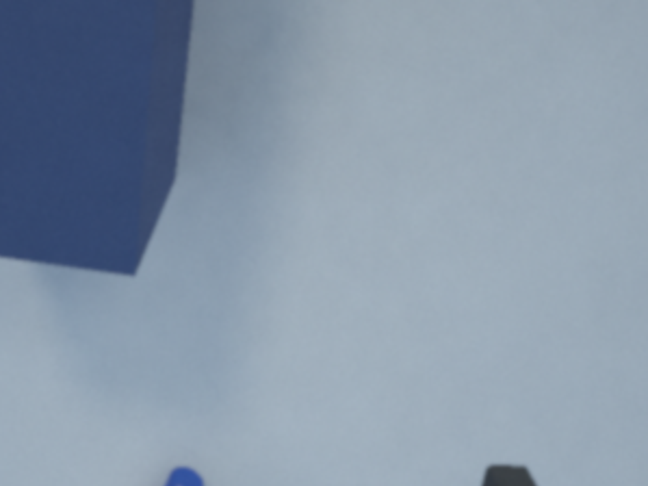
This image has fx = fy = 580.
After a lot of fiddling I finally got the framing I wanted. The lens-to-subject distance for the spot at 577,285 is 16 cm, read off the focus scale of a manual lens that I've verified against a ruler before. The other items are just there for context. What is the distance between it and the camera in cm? 16 cm
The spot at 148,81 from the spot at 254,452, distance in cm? 12.5 cm
